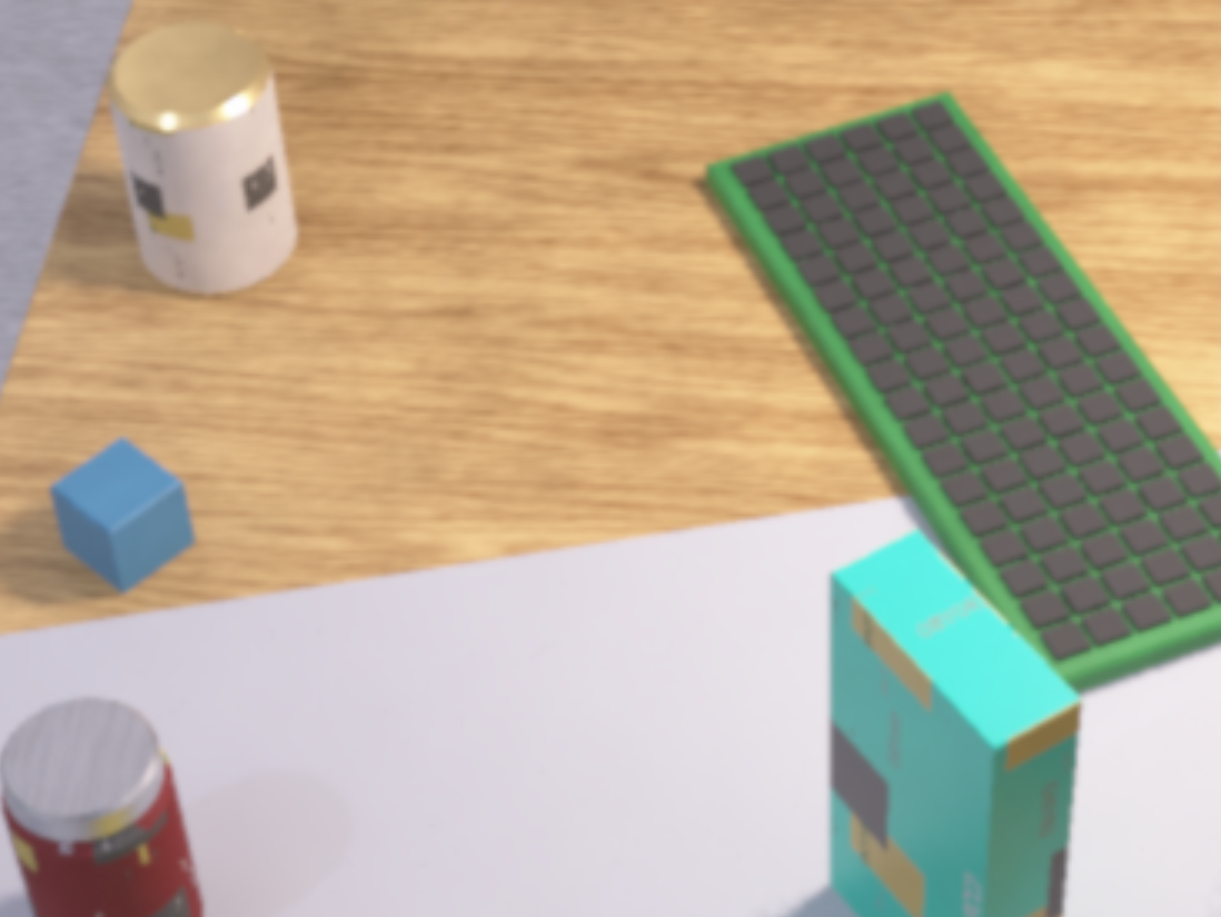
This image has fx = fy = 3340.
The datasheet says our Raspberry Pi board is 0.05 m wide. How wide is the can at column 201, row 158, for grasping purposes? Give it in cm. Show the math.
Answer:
Depth ~ 151.5 cm
Edge pixels: (128, 173), (281, 142)
Span in pixels = sqrt((281 - 128)**2 + (173 - 142)**2) = 156 px
Actual span = depth * span in pixels / focal length = 151.5 * 156 / 3340 = 7.1 cm
